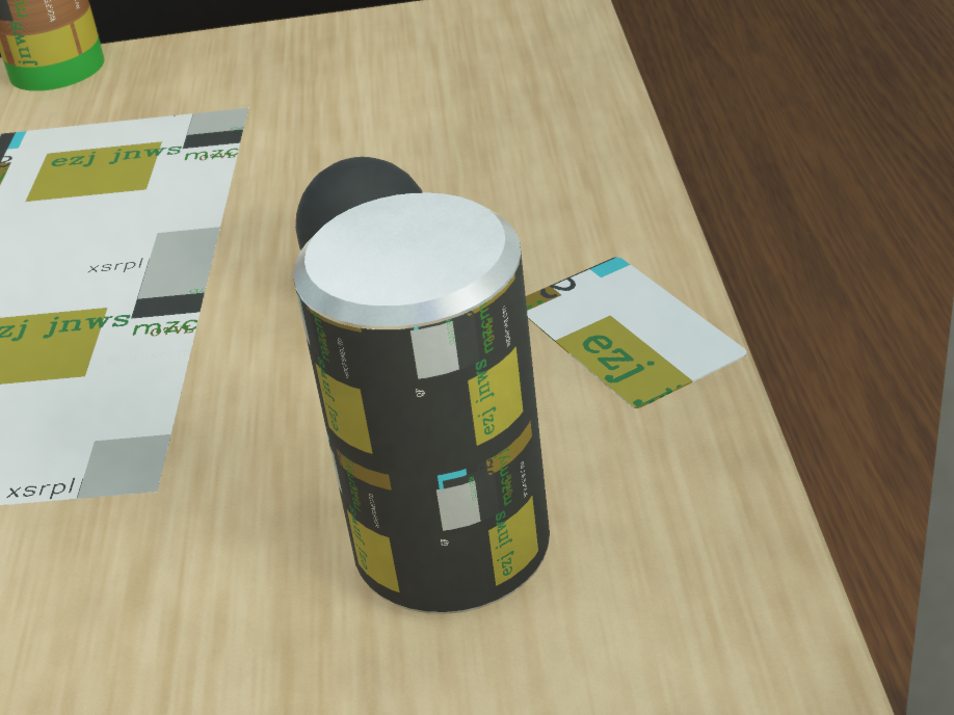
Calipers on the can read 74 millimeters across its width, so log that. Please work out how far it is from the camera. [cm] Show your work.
Real size = 7.4 cm, as given
Edges: (326, 425), (533, 381)
Apparent size = √((533 − 326)² + (425 − 381)²) = 212 px
Focal length ≈ 1430 px
Distance = focal length × real size ÷ apparent size = 1430 × 7.4 ÷ 212 = 49.9 cm
